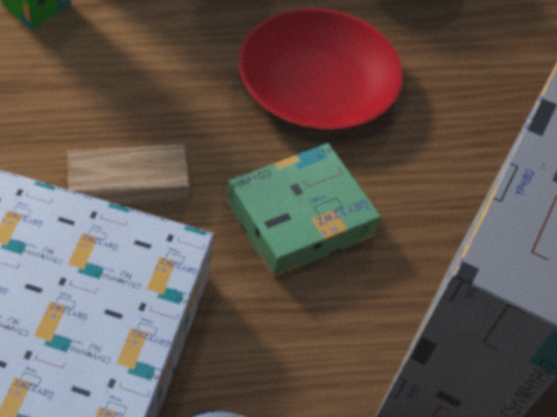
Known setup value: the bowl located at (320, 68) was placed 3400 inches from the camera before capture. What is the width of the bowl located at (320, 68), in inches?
5 inches.
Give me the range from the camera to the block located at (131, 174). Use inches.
26.1 inches.
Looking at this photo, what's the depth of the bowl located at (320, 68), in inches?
That 3400 inches doesn't fit this picture. I'd estimate 29.4 inches.
